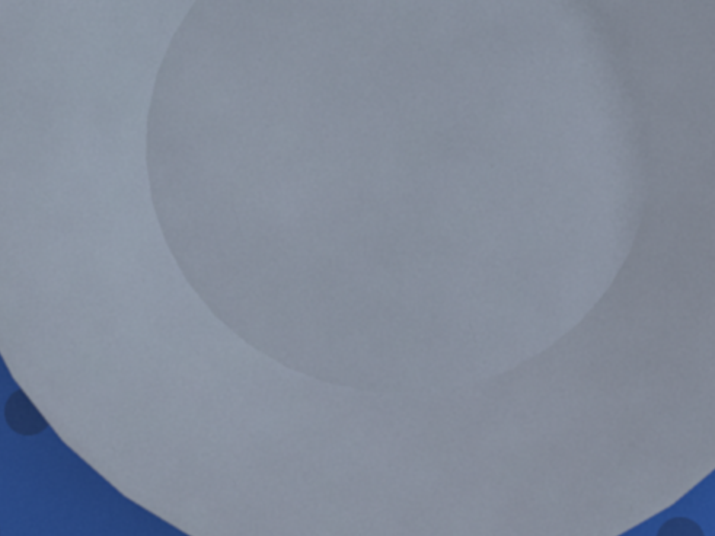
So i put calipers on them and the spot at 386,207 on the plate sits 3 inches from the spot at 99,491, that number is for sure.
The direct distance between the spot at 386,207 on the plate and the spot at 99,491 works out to 3 inches.
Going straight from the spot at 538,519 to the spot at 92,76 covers 5 inches.
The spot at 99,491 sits 15 inches from the camera.
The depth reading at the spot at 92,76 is 16 inches.
